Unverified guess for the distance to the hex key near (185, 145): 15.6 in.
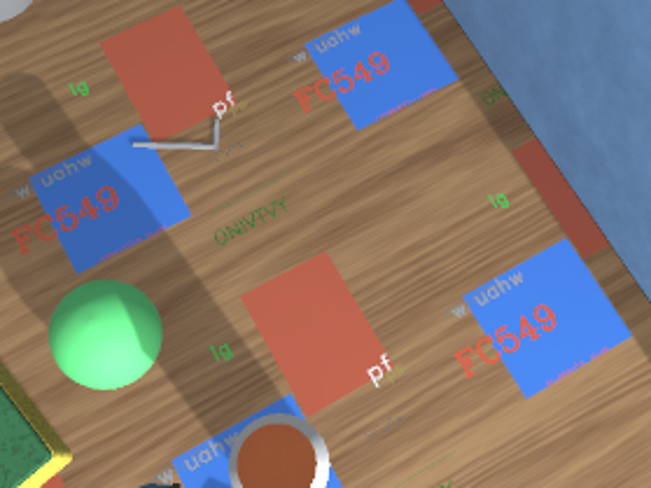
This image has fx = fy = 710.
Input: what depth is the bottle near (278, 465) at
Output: around 10.2 in
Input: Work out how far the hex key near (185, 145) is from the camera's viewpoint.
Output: around 16.8 in
